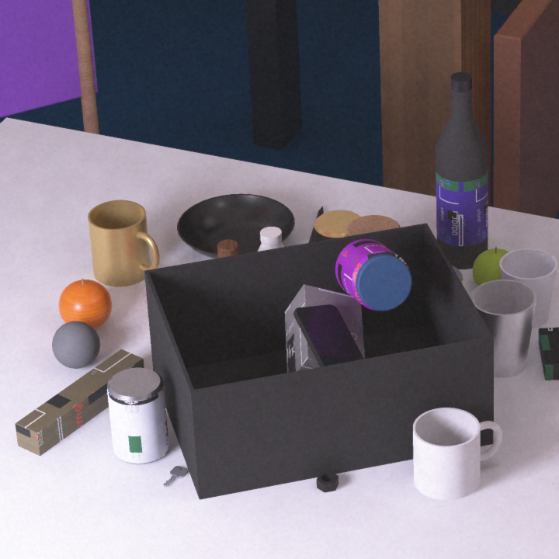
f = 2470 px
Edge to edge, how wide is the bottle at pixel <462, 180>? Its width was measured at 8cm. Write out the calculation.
Physical size = 8.0 cm (as stated)
No estimate is needed, so the answer is 8.0 cm.
